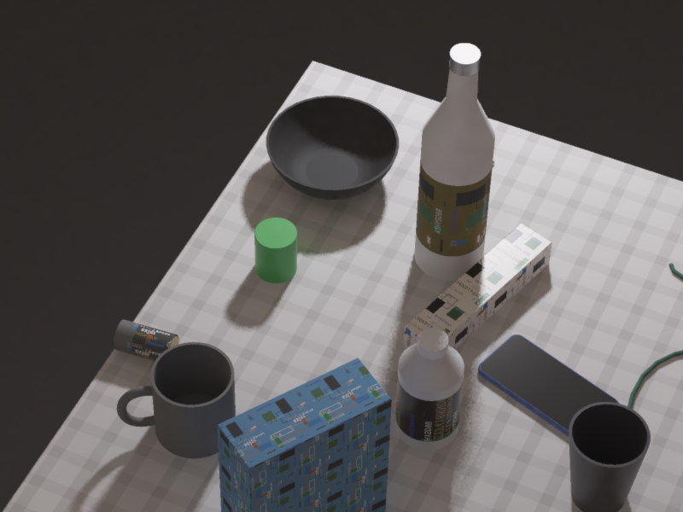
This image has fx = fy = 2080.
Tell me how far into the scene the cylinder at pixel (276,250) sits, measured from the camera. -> 7.3 feet
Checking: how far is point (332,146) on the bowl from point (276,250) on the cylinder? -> 0.7 feet
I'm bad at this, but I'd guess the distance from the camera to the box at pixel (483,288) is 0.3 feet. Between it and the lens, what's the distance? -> 7.3 feet
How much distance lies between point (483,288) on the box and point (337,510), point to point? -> 1.1 feet
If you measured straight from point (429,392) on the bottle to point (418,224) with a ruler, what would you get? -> 0.8 feet
